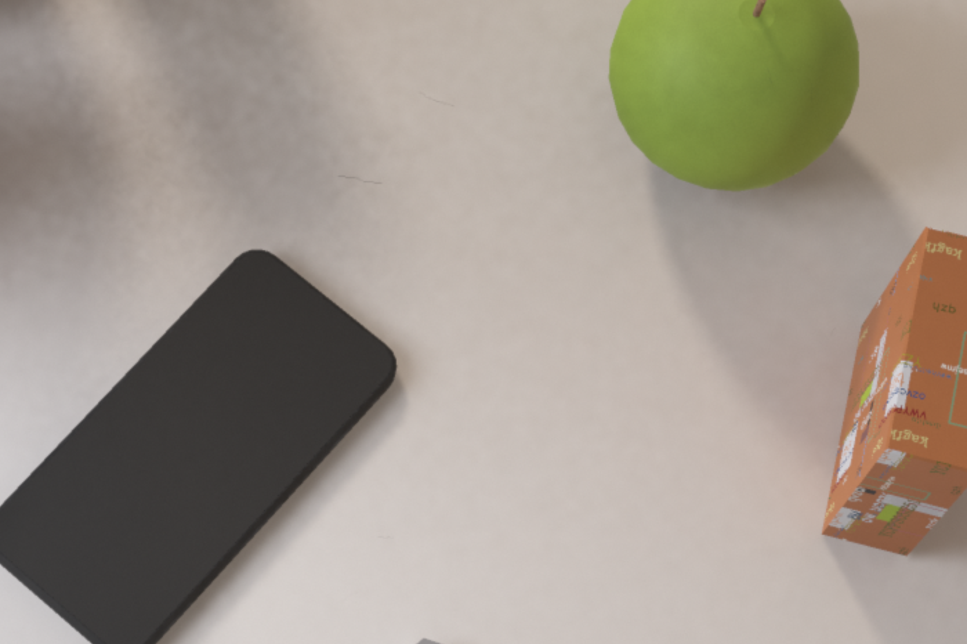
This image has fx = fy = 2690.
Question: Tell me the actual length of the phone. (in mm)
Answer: 142 mm.

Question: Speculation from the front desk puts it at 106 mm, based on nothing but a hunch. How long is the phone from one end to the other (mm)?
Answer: 142 mm.

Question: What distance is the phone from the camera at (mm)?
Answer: 893 mm.

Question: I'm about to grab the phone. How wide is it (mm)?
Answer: 69 mm.

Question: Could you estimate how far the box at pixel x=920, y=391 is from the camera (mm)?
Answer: 820 mm.

